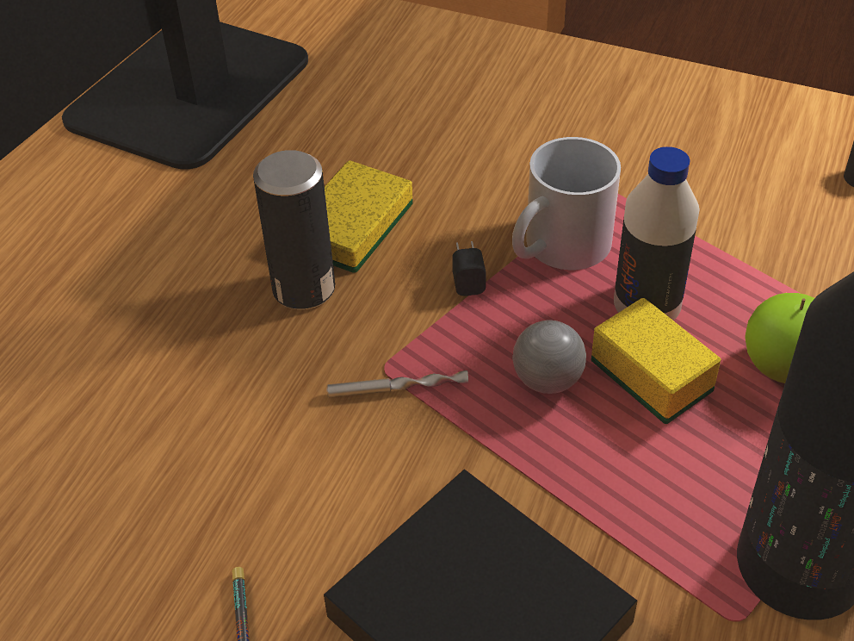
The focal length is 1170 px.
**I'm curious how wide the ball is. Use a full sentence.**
In reality, the ball is 5.5cm wide.

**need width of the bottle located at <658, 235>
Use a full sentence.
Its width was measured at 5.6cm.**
In reality, the bottle located at <658, 235> is 5.6cm wide.

